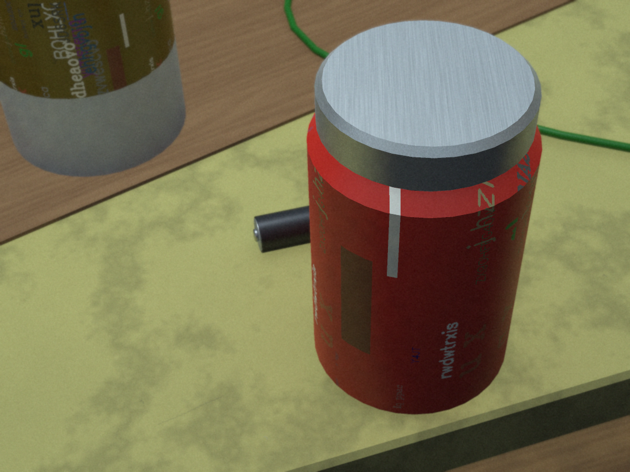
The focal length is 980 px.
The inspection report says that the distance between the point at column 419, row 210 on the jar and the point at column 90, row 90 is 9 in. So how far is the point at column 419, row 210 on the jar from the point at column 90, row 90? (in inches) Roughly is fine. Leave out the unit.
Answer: 9
